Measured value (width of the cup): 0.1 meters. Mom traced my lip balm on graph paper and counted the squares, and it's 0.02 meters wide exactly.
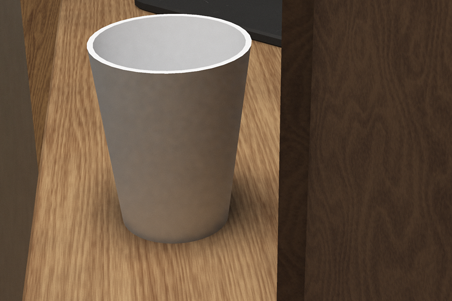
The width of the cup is 0.1 meters.
